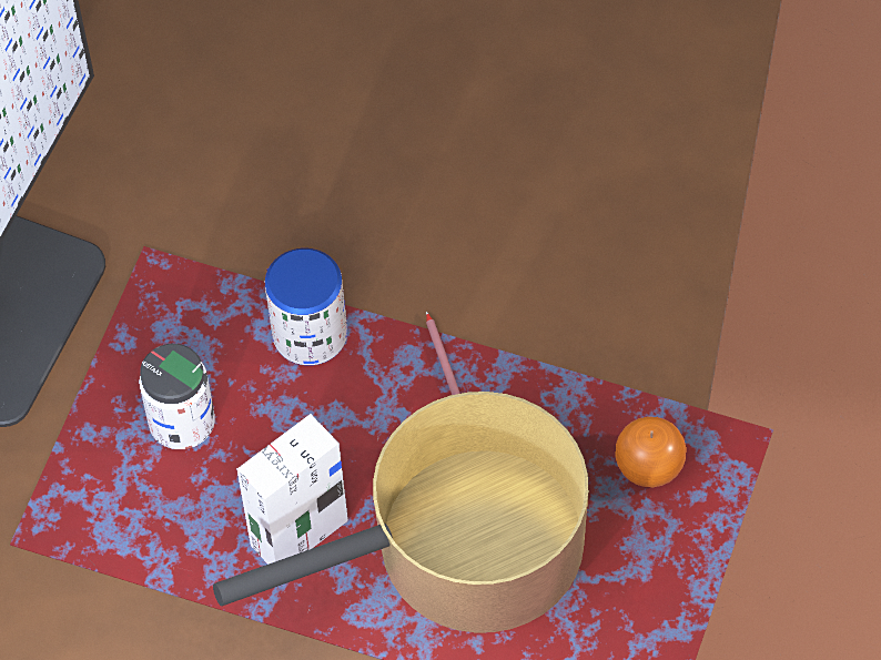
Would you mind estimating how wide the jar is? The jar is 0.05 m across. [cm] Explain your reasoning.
Actual size = 5.0 cm, as given
There's nothing to calculate: the width is 5.0 cm.
